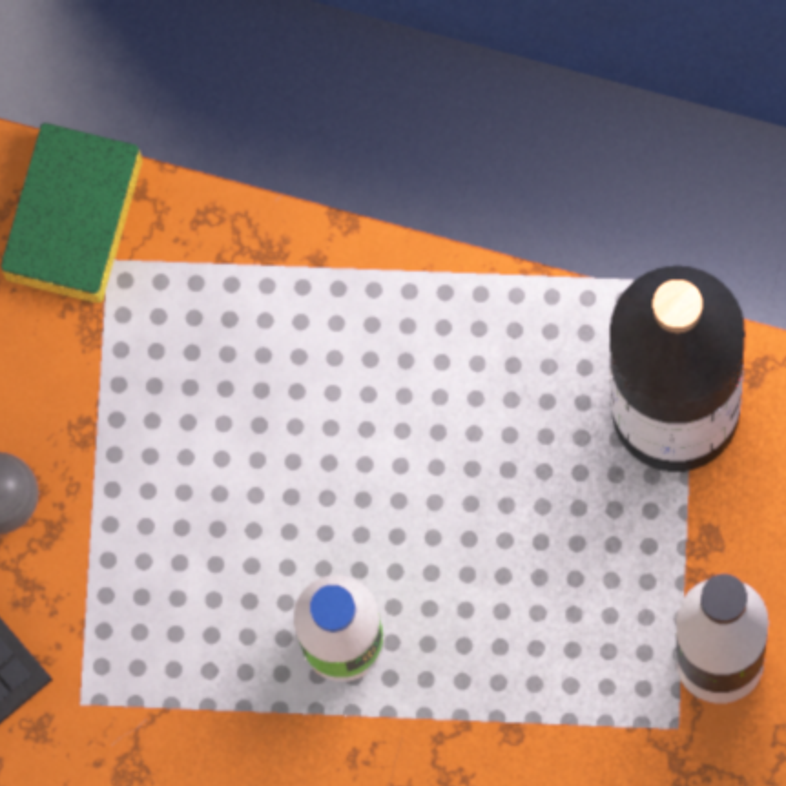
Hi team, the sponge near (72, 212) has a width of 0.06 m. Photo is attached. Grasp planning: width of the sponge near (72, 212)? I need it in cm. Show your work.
Physical size ~ 6.0 cm (your figure)
There's nothing to calculate: the width is 6.0 cm.
